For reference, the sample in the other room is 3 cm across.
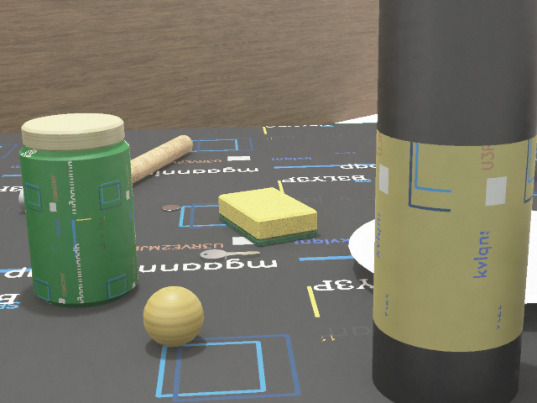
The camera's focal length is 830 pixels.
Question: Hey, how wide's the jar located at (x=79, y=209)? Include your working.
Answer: Distance: about 61.3 cm
Edge pixels: (26, 214), (133, 206)
Apparent size = sqrt((133 - 26)^2 + (214 - 206)^2) = 107 px
Actual size = distance * apparent size / focal length = 61.3 * 107 / 830 = 7.9 cm
